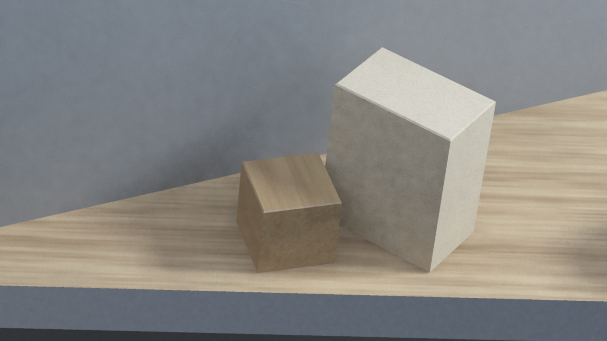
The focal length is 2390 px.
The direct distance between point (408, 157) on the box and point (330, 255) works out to 7 centimeters.
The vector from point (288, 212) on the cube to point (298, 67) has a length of 9 centimeters.
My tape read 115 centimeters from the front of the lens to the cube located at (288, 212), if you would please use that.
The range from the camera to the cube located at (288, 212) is 115 centimeters.
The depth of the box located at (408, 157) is 115 centimeters.
